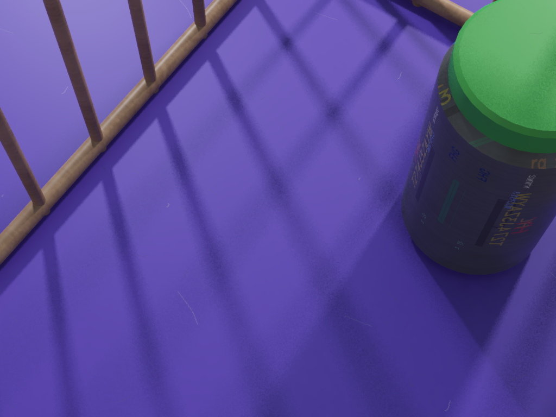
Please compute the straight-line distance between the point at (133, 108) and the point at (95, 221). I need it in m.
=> 0.066 m
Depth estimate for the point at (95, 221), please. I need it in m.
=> 0.456 m
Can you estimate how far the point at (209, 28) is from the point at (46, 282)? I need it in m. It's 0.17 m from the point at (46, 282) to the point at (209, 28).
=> 0.17 m
